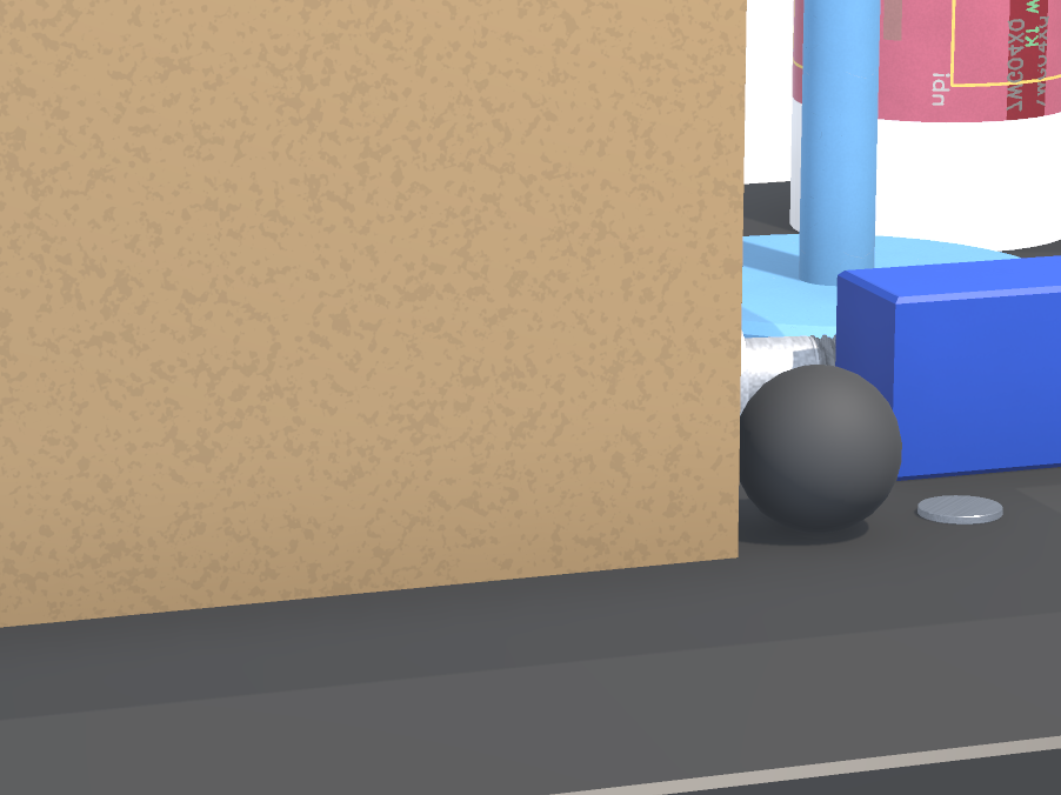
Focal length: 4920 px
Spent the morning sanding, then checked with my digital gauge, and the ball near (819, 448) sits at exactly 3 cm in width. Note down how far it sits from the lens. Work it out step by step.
Actual size = 3.0 cm, as given
Edges: (740, 449), (901, 449)
Size in the image = 901 - 740 = 161 px
Depth = focal length * actual size / size in the image = 4920 * 3.0 / 161 = 91.7 cm
